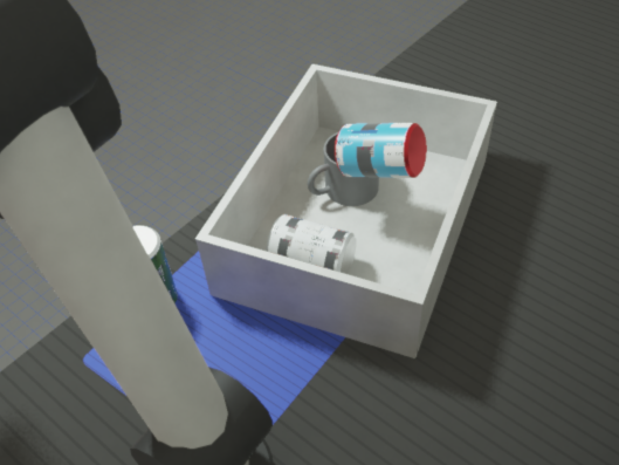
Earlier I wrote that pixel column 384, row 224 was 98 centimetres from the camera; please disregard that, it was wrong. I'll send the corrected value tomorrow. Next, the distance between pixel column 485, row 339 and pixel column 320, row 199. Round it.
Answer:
34 centimetres
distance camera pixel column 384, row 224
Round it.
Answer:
105 centimetres
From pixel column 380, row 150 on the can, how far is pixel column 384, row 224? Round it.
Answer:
16 centimetres
